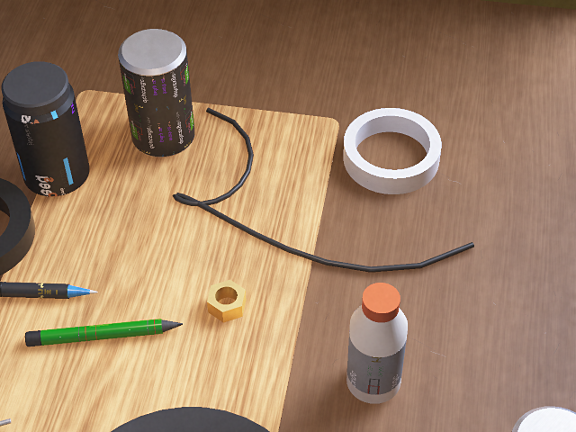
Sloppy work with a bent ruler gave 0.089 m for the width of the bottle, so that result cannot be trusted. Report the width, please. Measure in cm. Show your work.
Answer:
Depth ≈ 92.3 cm
Edges: (349, 340), (405, 346)
Span in pixels = sqrt((405 - 349)^2 + (346 - 340)^2) = 56 px
Focal length ≈ 1130 px
True span = depth * span in pixels / focal length = 92.3 * 56 / 1130 = 4.6 cm
